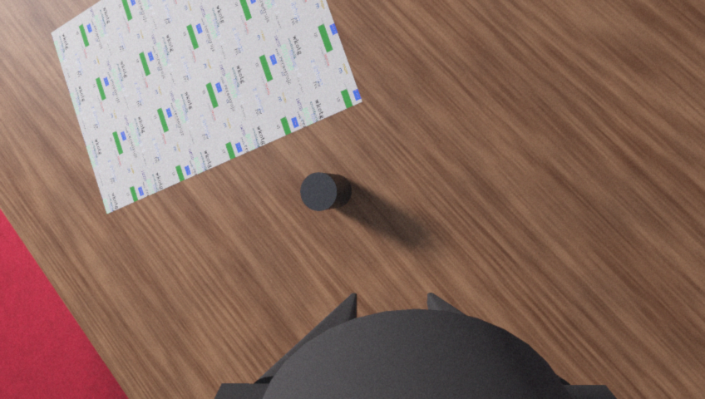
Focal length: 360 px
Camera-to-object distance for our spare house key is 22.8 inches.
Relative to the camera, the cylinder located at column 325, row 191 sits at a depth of 10.6 inches.
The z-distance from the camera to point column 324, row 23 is 12.2 inches.
